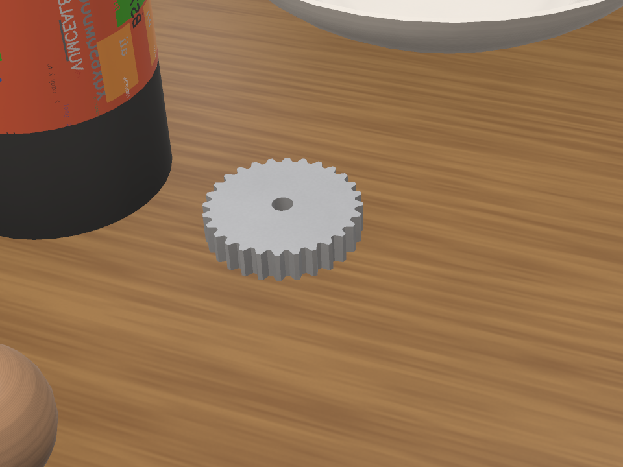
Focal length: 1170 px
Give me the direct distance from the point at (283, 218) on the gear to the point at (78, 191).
About 6.4 centimeters.

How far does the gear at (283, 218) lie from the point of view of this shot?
About 35.4 centimeters.

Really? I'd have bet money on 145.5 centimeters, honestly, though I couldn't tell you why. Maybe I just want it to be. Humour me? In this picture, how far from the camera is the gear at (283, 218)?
About 35.4 centimeters.

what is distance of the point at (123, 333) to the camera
About 33.2 centimeters.

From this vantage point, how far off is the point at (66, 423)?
About 30.6 centimeters.

